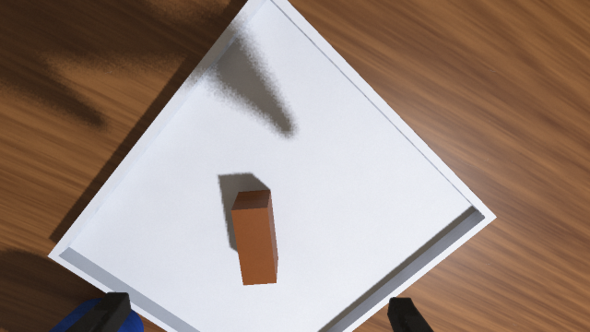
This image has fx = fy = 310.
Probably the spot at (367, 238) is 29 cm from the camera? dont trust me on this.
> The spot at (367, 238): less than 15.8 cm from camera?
No.
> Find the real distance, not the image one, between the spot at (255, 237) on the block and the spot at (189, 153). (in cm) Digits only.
7.1
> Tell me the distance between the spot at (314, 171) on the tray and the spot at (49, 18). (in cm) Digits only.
18.4
